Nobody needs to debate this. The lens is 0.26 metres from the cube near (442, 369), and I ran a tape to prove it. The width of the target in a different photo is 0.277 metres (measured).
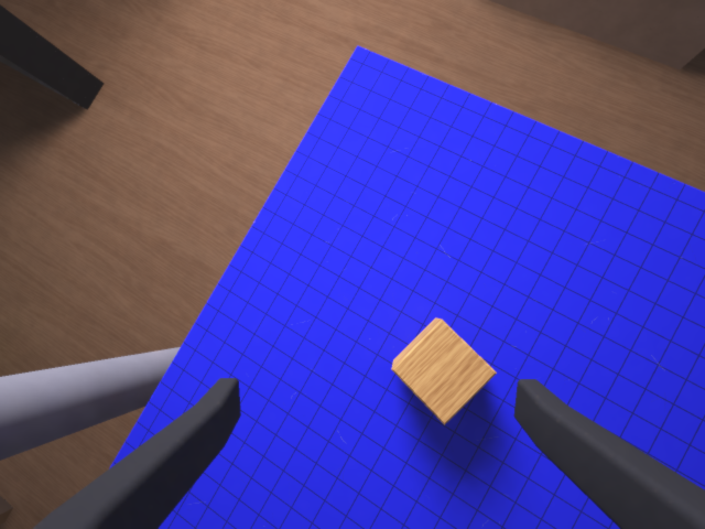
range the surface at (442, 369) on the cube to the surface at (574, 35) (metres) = 1.552
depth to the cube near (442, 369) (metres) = 0.26
